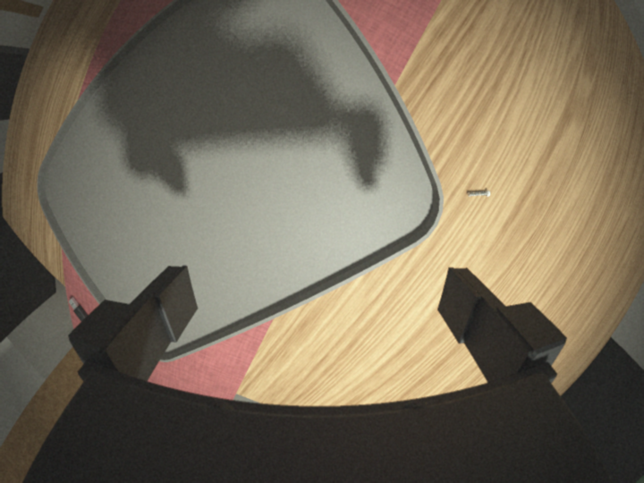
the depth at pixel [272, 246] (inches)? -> 6.5
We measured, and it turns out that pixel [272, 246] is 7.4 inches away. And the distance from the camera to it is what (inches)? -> 7.4
